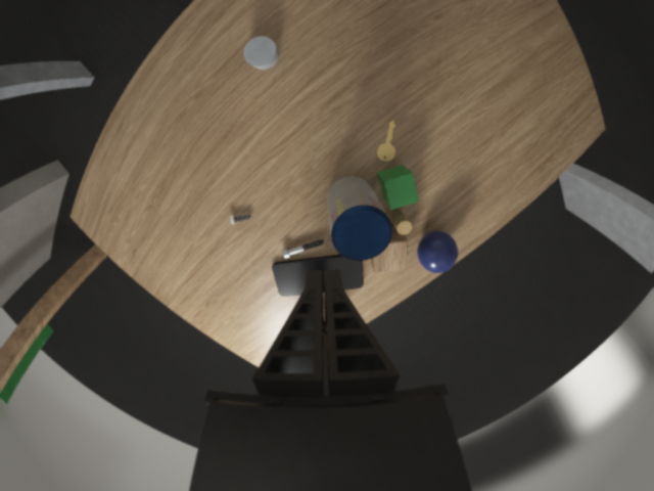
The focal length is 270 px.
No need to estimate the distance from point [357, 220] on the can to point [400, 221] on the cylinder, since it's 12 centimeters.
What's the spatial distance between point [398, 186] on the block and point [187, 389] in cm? 267.2 centimeters
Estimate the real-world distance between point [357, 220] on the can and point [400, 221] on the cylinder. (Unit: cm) 12 centimeters
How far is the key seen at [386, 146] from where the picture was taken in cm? 35.5 centimeters
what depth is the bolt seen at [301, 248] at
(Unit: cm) 42.4 centimeters
